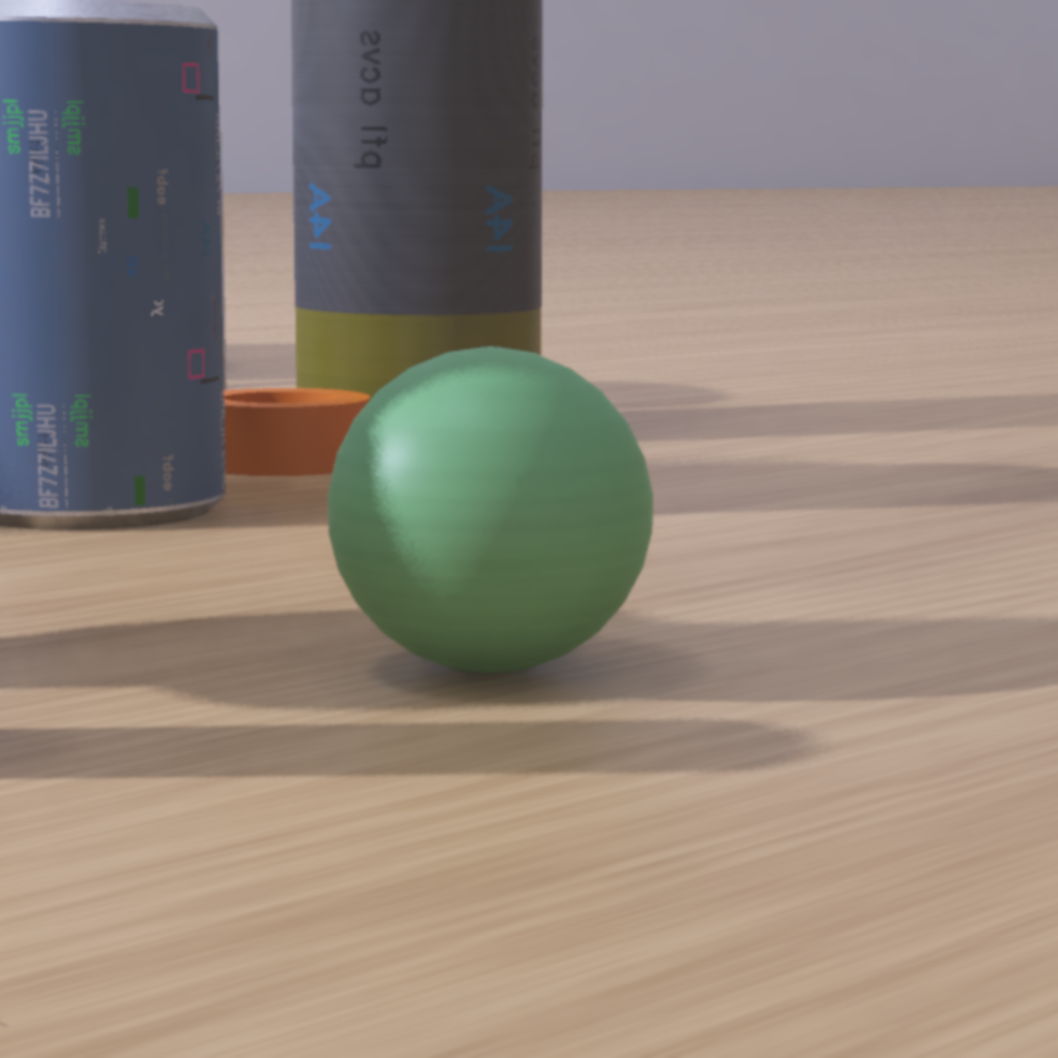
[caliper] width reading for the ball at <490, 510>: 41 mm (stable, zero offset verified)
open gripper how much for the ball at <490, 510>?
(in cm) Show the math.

Real span = 4.1 cm (given)
So the width is 4.1 cm.
